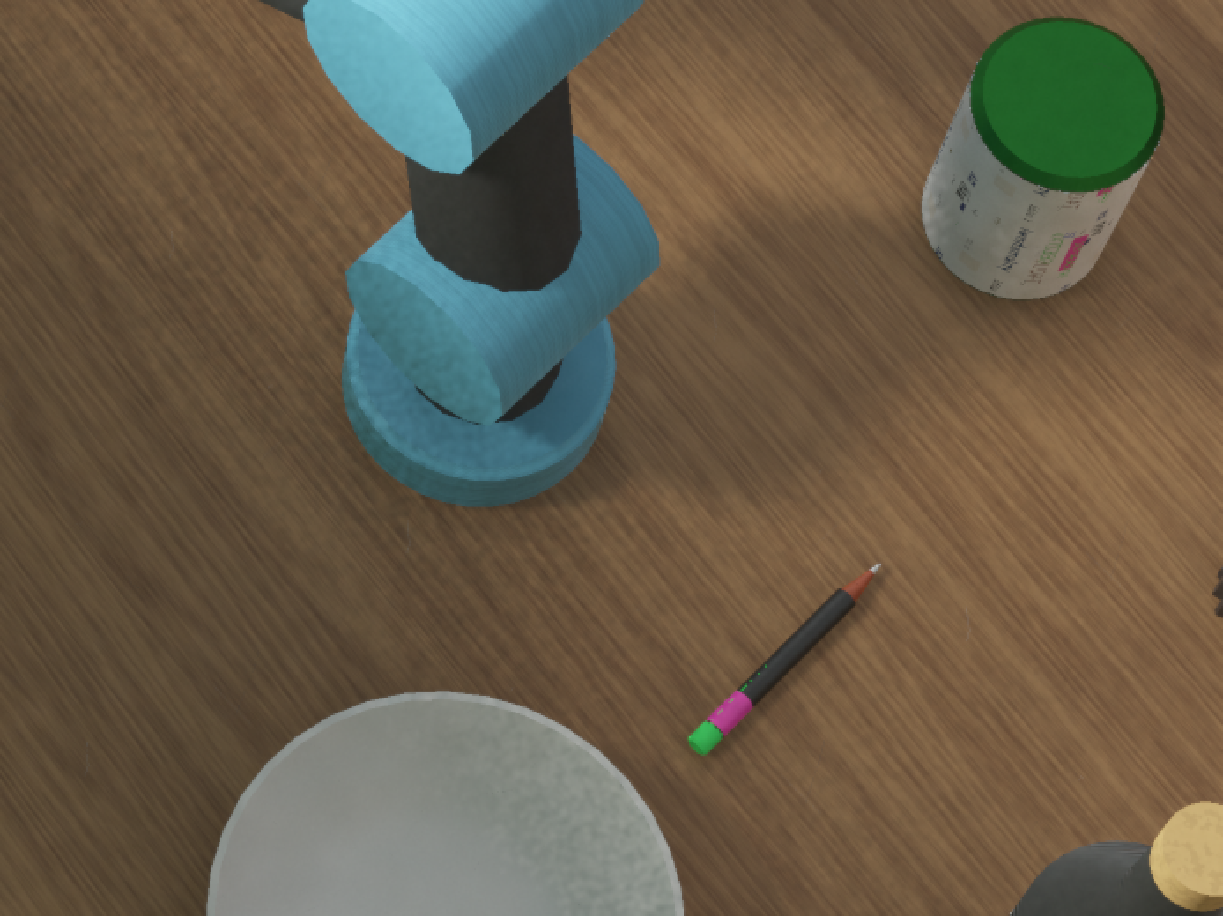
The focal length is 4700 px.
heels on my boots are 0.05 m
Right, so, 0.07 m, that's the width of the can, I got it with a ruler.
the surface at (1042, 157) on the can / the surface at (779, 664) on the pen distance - 0.21 m
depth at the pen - 1.74 m
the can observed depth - 1.72 m
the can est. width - 0.07 m
